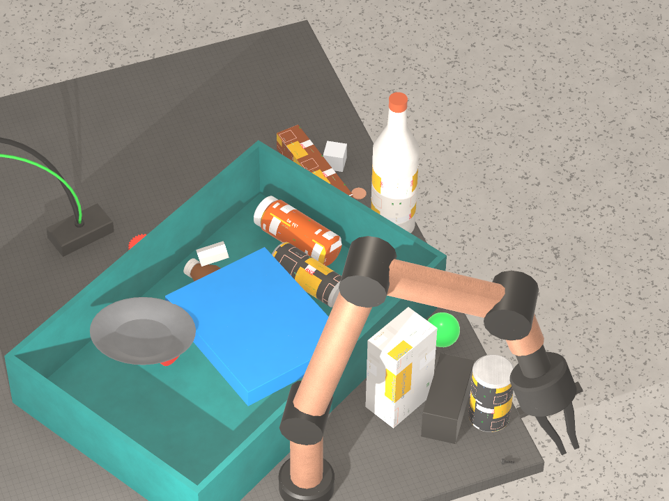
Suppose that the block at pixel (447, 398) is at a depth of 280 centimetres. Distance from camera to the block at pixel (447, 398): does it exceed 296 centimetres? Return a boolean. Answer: false
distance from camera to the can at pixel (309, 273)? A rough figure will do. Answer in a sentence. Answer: That's 295 centimetres.
